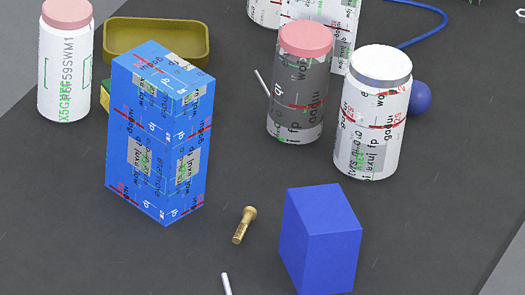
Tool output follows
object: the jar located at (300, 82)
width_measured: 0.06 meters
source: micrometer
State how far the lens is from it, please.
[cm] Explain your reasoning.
Physical span = 6.0 cm (from the question)
Edges: (272, 78), (328, 86)
Span in pixels = √((328 - 272)² + (86 - 78)²) = 57 px
Focal length ≈ 1860 px
Distance = focal length · physical span / span in pixels = 1860 · 6.0 / 57 = 195.8 cm
